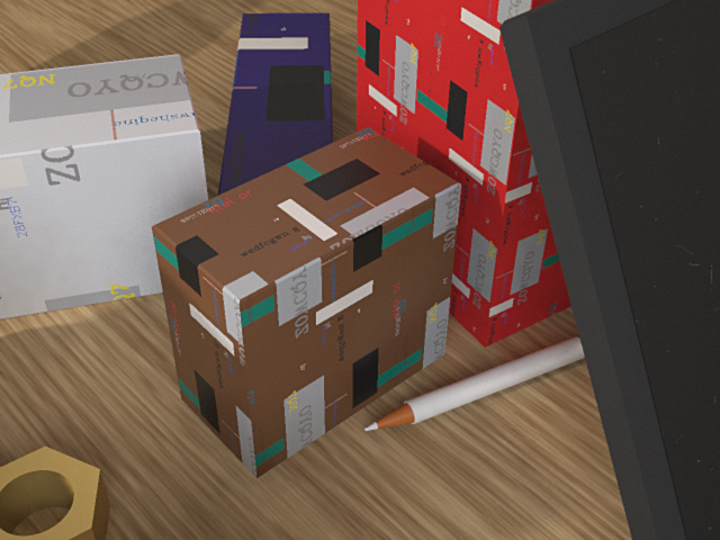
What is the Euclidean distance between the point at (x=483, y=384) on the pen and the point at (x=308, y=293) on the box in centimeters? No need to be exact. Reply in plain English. Between the point at (x=483, y=384) on the pen and the point at (x=308, y=293) on the box, the distance is 9 cm.
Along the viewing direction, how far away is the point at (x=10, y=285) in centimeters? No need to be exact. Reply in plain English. Along the camera's viewing axis, the point at (x=10, y=285) is 37 cm out.
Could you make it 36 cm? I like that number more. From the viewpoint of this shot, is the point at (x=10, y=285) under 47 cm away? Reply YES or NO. YES
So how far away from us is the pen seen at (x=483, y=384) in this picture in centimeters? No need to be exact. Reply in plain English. The camera is separated from the pen seen at (x=483, y=384) by 35 cm.
